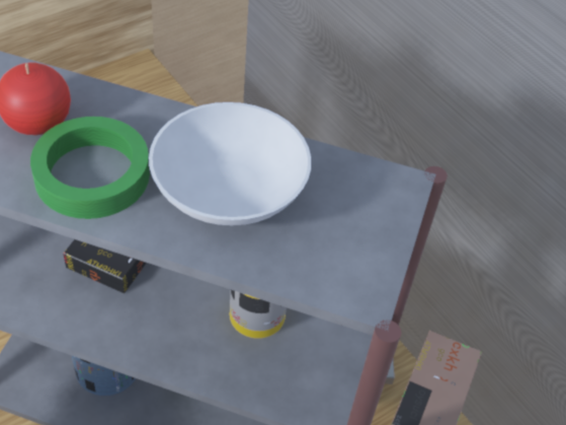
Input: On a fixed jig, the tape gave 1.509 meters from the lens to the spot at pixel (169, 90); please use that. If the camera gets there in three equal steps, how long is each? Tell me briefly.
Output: That would be 0.503 meters.
